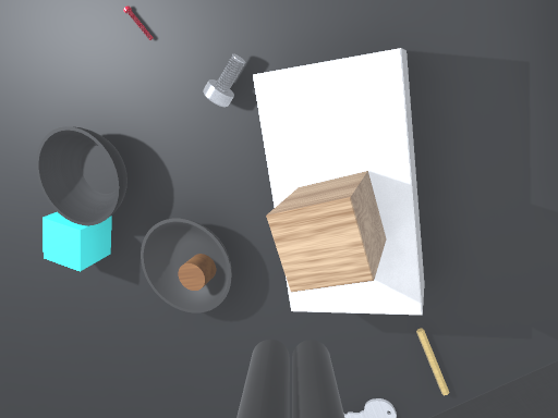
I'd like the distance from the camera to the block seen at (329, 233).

roughly 23.9 centimeters

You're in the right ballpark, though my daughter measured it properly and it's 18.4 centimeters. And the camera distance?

18.4 centimeters

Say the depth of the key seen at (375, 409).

roughly 30.5 centimeters

